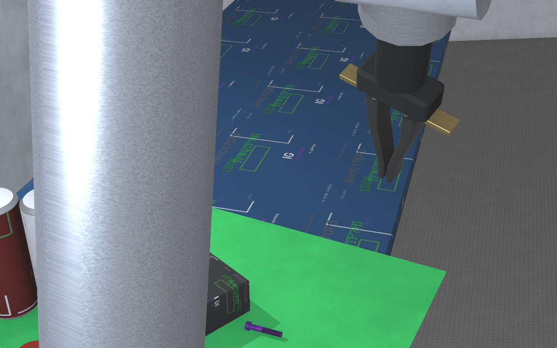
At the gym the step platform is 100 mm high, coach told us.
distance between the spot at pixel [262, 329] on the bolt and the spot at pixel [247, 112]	528 mm.
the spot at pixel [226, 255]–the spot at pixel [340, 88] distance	516 mm.
